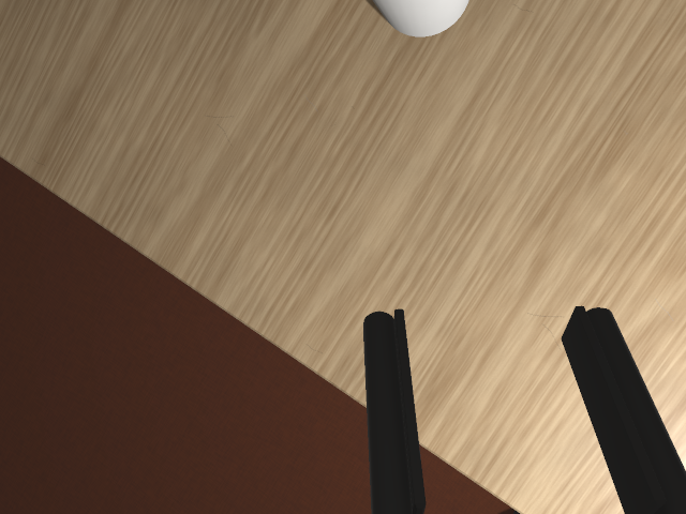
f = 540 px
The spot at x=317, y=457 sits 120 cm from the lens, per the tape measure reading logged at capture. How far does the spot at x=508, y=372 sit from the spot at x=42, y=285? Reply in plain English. The Euclidean distance from the spot at x=42, y=285 to the spot at x=508, y=372 measures 129.8 cm.
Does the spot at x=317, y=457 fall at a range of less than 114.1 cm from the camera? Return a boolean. false
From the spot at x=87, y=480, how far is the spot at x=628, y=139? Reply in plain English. The segment joining the spot at x=87, y=480 and the spot at x=628, y=139 has a length of 141.7 cm.
